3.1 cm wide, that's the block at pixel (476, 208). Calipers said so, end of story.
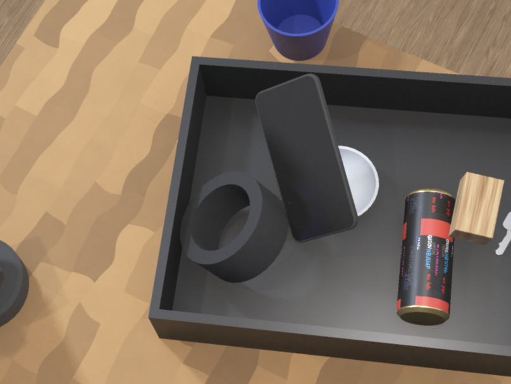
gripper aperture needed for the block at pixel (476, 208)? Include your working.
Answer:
Actual size = 3.1 cm (from the question)
There's nothing to calculate: the width is 3.1 cm.
